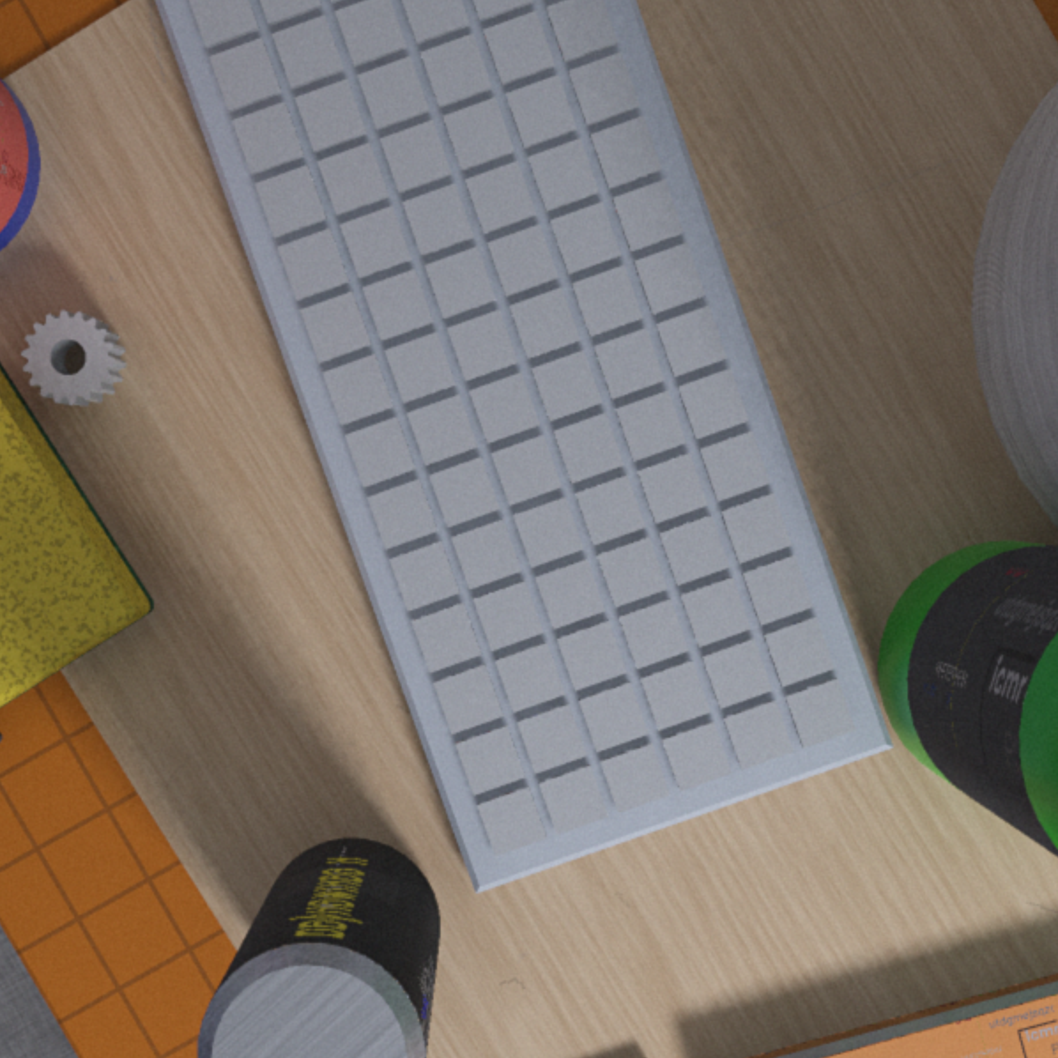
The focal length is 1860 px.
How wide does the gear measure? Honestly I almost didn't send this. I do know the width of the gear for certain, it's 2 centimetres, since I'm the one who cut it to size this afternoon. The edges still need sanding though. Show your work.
True size ≈ 2.0 cm (given)
No estimate is needed, so the answer is 2.0 cm.
